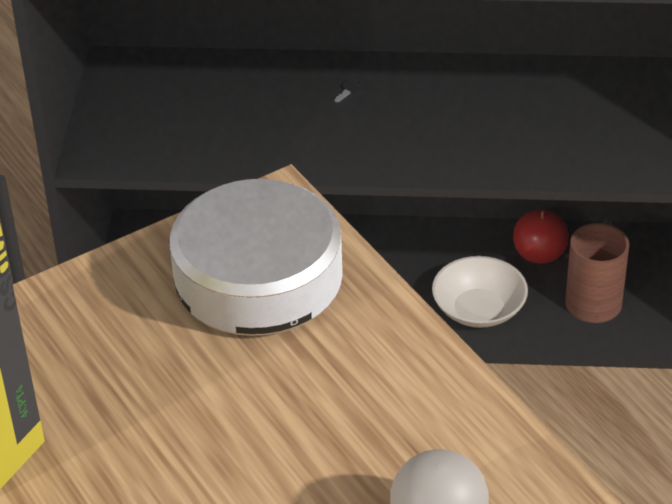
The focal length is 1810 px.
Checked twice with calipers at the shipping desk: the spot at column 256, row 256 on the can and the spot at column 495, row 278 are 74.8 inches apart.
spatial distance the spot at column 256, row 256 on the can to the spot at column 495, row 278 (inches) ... 74.8
